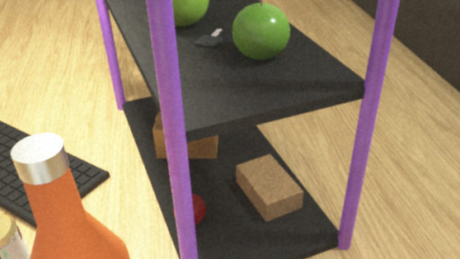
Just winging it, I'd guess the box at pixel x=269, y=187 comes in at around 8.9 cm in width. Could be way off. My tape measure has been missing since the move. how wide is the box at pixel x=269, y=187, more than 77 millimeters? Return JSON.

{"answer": false}

